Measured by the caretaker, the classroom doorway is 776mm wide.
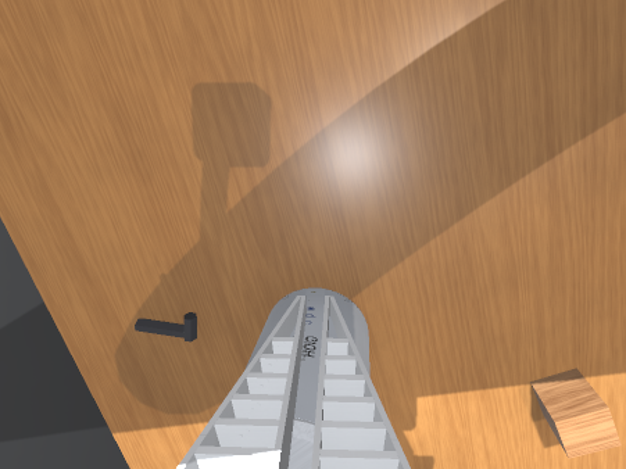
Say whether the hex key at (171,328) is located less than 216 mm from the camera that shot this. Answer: No
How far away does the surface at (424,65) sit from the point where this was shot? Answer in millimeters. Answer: 180 mm
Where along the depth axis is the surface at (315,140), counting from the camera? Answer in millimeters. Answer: 206 mm
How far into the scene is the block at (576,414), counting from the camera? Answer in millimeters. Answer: 214 mm
